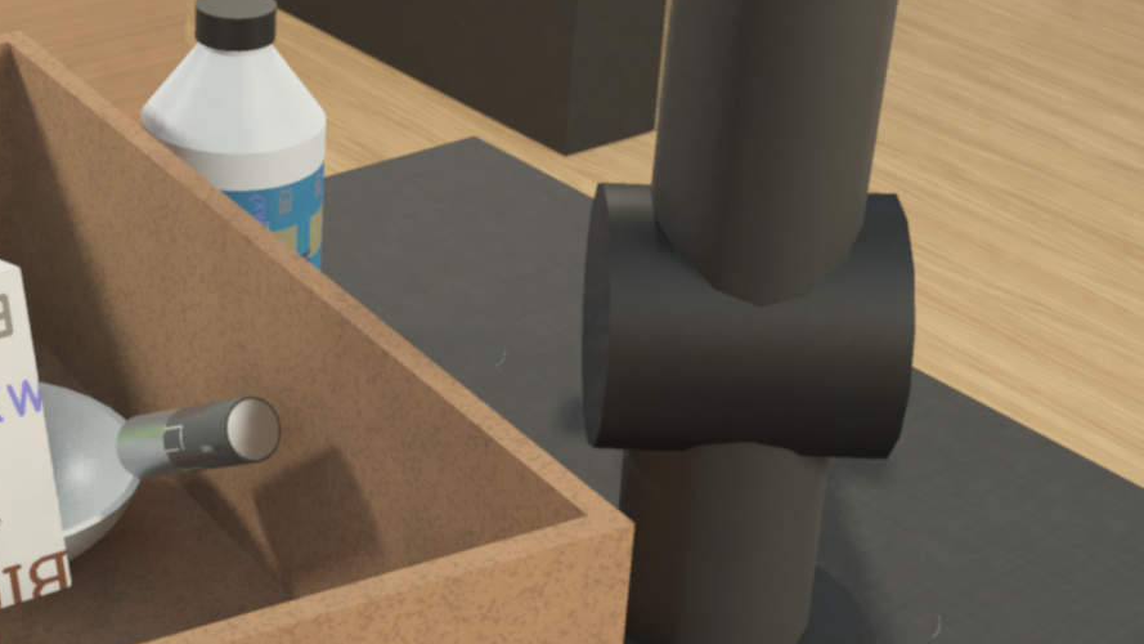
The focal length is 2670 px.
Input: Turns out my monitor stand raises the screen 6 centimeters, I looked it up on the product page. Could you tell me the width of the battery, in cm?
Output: 2 cm
